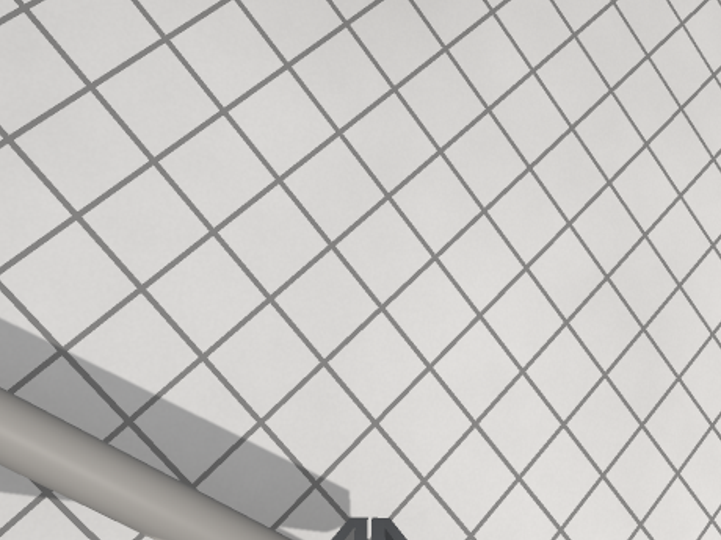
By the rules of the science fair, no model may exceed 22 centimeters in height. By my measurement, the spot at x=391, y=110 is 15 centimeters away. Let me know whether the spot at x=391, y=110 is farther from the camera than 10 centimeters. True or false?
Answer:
True
